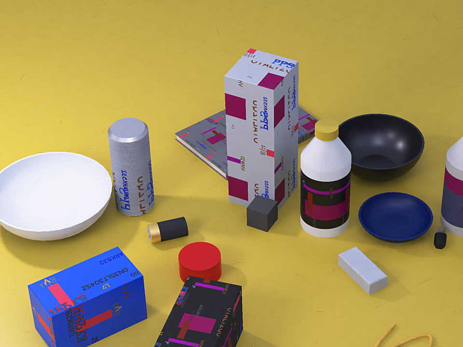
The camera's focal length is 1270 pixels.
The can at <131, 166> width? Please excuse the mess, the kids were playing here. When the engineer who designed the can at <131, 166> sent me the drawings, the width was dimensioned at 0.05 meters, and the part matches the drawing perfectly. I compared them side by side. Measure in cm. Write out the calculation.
Real size ≈ 5.0 cm (given)
No estimate is needed, so the answer is 5.0 cm.
